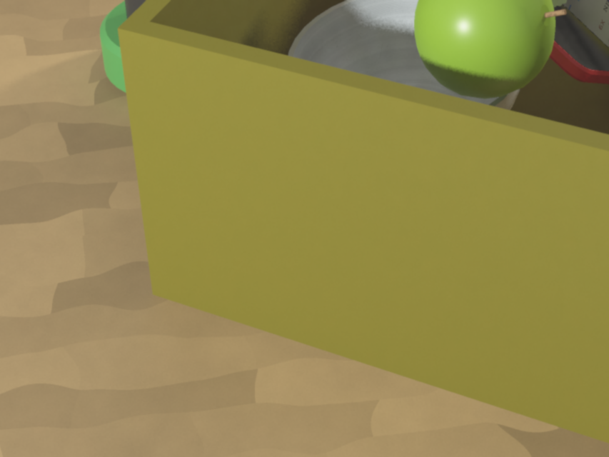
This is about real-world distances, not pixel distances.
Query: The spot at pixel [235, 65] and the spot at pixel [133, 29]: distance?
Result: Looks like 5.2 centimetres.
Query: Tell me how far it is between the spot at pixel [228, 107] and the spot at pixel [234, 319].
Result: Around 14 centimetres.
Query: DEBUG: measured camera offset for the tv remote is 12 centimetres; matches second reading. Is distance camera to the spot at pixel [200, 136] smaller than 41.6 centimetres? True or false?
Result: false
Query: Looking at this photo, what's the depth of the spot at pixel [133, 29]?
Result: I'd say 54.7 centimetres.
